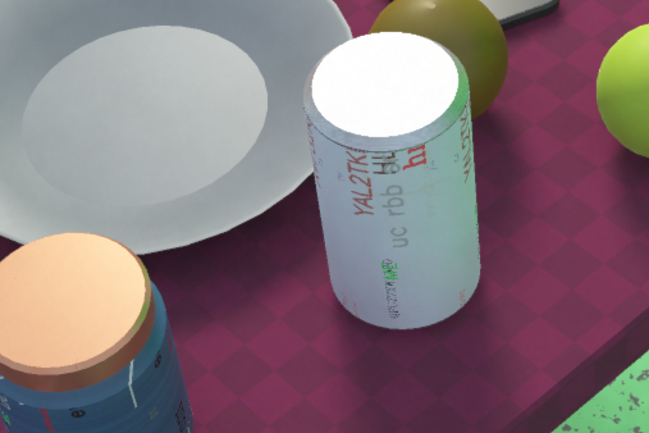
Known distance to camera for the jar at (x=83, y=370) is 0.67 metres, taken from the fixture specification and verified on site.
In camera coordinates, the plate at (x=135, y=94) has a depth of 0.88 metres.
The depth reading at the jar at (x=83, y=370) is 0.67 metres.
